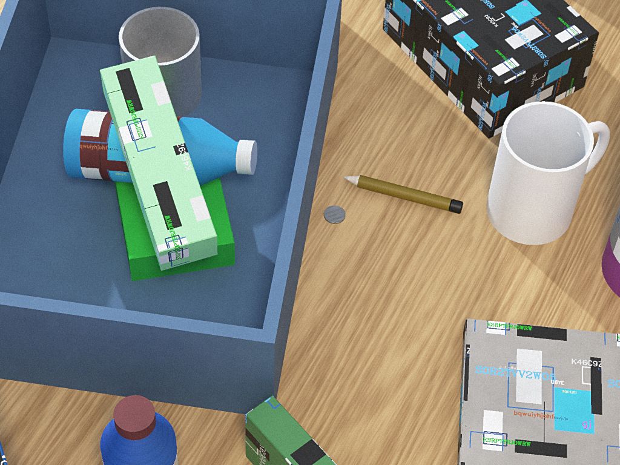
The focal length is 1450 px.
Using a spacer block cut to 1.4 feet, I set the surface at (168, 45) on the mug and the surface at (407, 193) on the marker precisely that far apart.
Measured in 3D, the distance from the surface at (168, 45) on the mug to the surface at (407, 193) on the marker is 1.4 feet.
